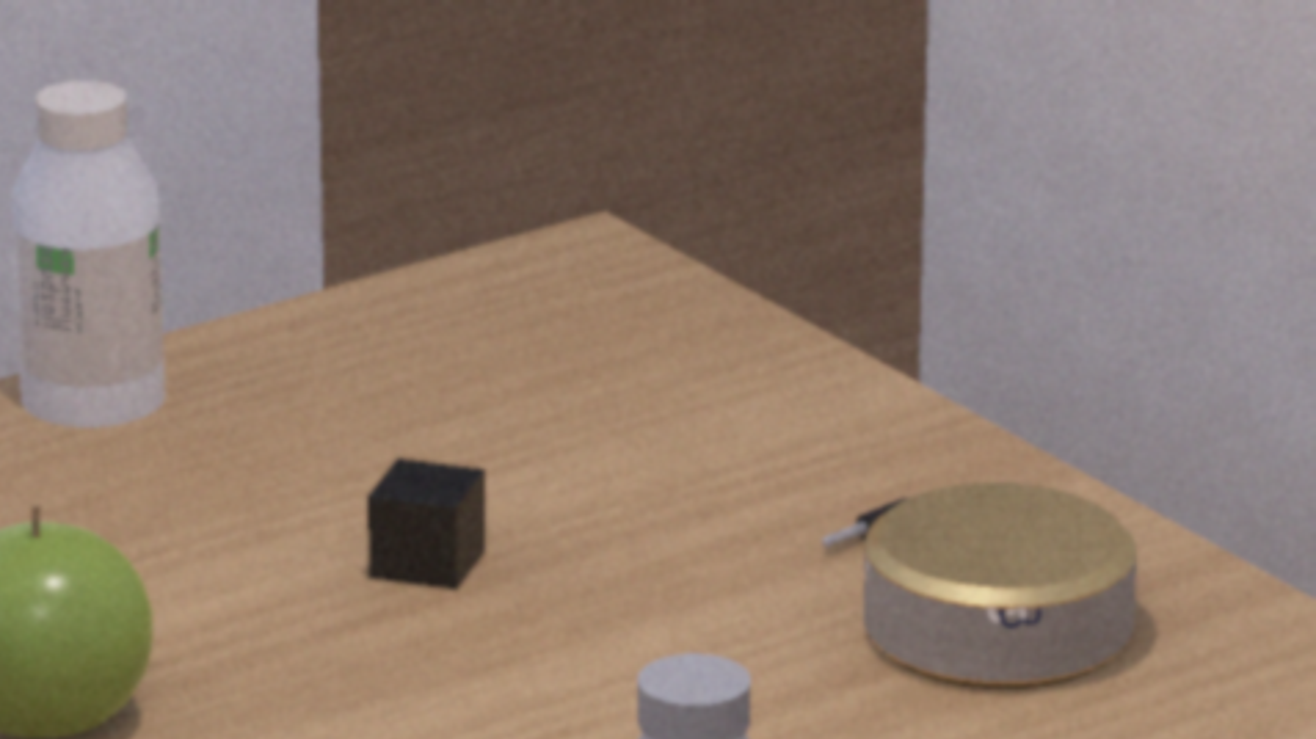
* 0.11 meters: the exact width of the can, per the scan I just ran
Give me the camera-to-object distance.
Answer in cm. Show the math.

Actual size = 11.0 cm (your figure)
Endpoints: (864, 585), (1135, 585)
Apparent size = 1135 - 864 = 271 px
Focal length ≈ 6330 px
Distance = focal length * actual size / apparent size = 6330 * 11.0 / 271 = 256.9 cm
